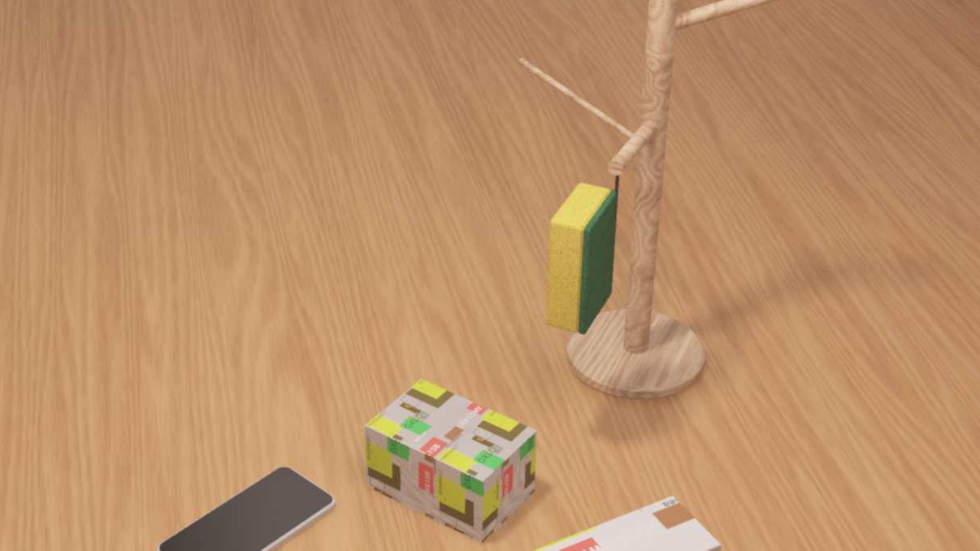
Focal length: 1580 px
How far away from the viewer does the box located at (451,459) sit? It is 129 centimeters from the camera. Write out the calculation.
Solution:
Depth ≈ 129.0 cm, as given
So the depth is 129.0 cm.
